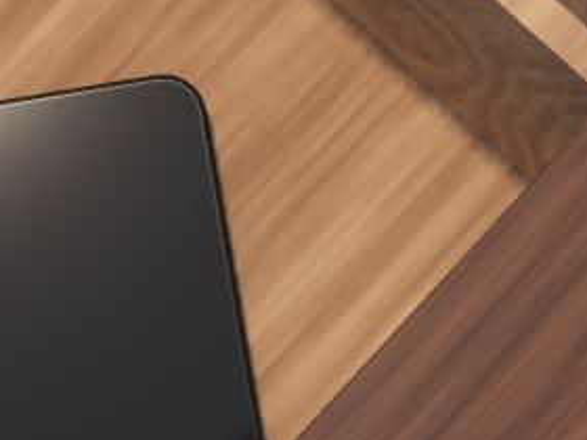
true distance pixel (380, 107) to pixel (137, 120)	60 millimetres
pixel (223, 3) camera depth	480 millimetres
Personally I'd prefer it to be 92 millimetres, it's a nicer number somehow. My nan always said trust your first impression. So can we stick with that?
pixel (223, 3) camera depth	480 millimetres
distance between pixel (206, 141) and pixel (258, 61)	26 millimetres
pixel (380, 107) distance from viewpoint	480 millimetres
